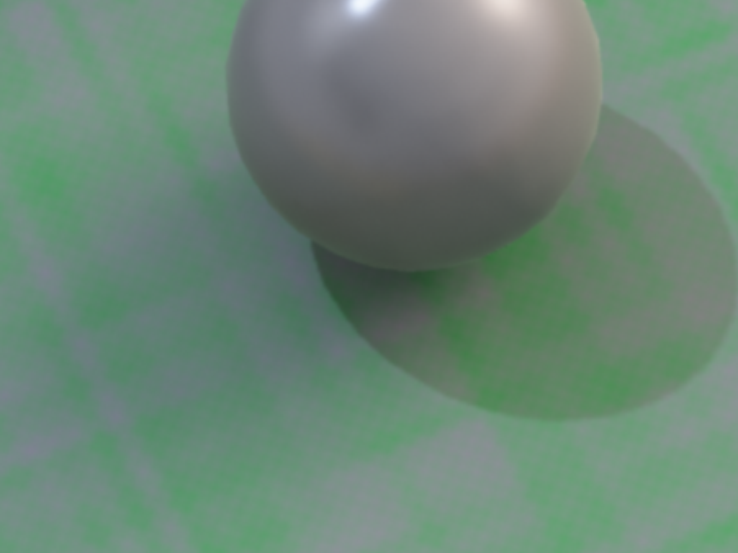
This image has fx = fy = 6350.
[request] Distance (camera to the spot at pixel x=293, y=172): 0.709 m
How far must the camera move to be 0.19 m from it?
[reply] 0.519 m
